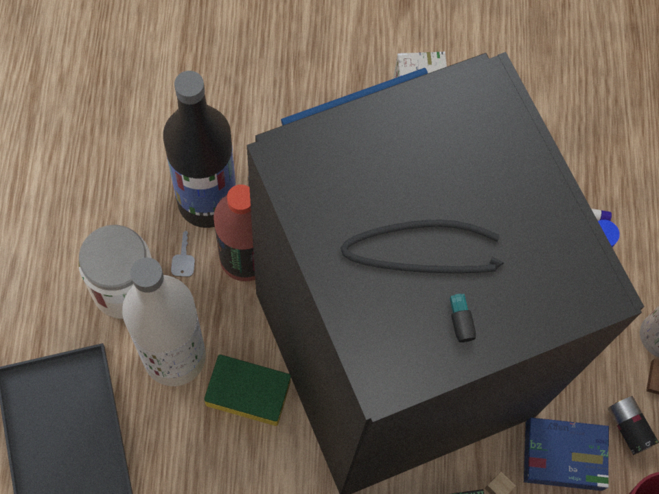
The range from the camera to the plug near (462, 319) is 91.2 centimetres.
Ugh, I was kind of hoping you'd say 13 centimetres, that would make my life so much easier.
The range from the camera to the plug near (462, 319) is 91.2 centimetres.
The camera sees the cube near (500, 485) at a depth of 126.9 centimetres.
